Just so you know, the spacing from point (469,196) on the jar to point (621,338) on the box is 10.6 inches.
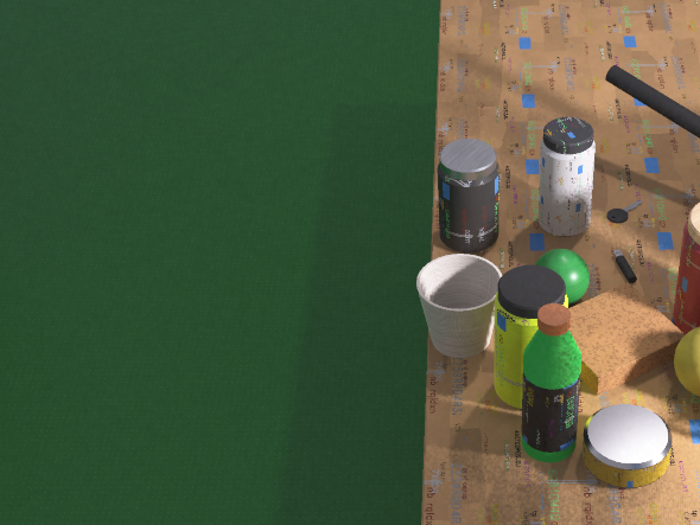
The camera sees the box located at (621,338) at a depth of 59.3 inches.
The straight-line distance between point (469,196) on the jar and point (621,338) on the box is 10.6 inches.
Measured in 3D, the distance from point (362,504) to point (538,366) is 52.2 inches.
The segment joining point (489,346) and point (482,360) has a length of 1 inch.
